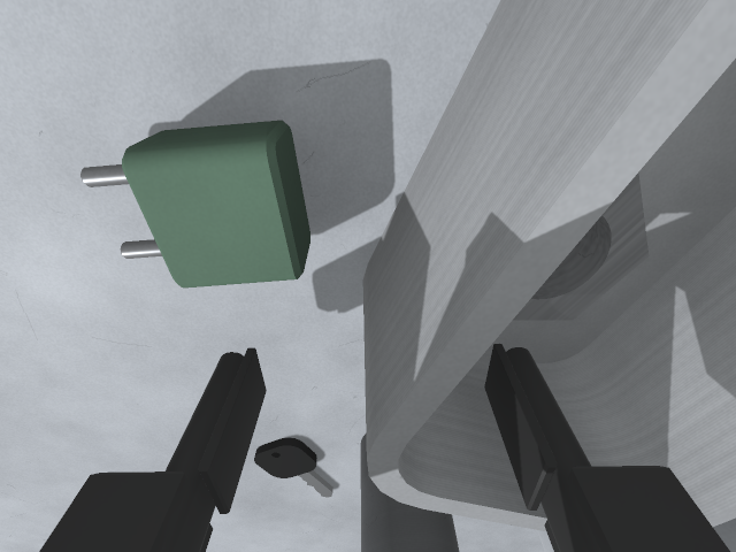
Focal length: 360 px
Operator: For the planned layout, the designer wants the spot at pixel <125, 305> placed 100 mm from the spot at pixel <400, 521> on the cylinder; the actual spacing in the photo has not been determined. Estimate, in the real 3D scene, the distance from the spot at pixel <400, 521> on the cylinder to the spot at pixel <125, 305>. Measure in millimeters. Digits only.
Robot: 117
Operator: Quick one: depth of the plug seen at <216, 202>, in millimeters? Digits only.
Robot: 73
